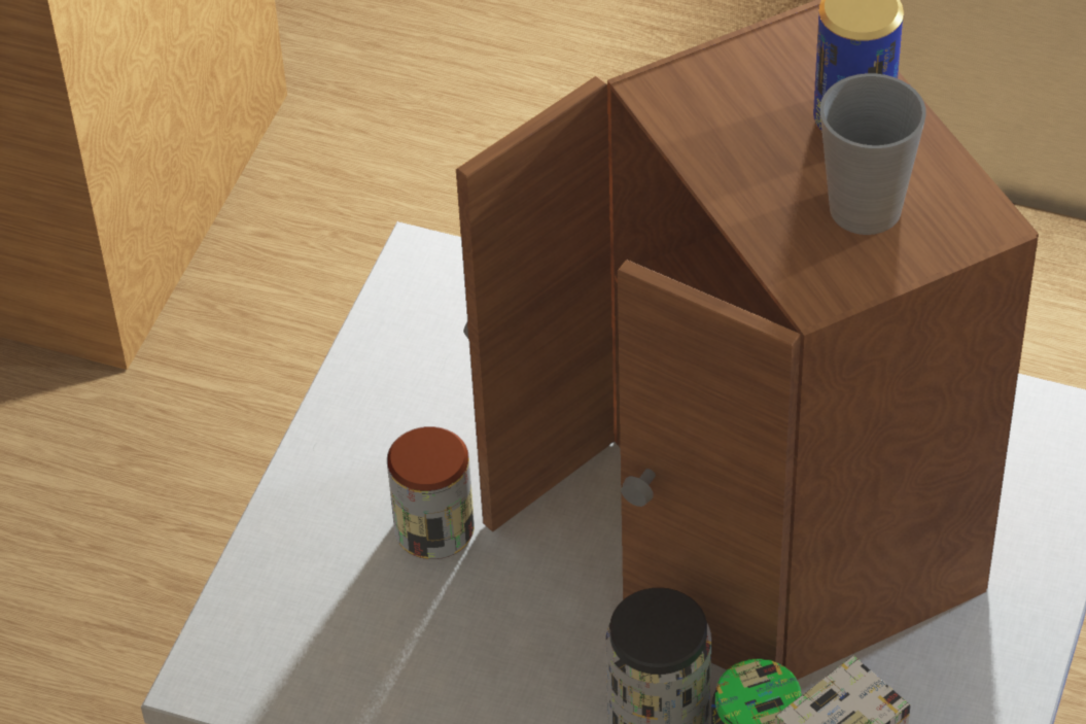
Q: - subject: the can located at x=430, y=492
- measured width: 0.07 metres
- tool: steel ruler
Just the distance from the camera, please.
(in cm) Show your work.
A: Actual span ≈ 7.0 cm (from the question)
Endpoints: (391, 496), (470, 488)
Span in the image = √((470 − 391)² + (496 − 488)²) = 79 px
Focal length ≈ 2960 px
Distance from the camera = focal length × actual span ÷ span in the image = 2960 × 7.0 ÷ 79 = 262.3 cm
